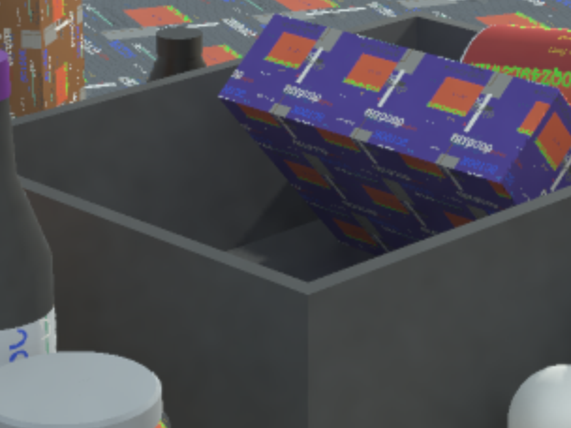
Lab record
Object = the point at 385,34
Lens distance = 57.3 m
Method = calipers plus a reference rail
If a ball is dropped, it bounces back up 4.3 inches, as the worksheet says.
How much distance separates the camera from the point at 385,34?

That 57.3 m doesn't fit this picture. I'd estimate 57.3 inches.

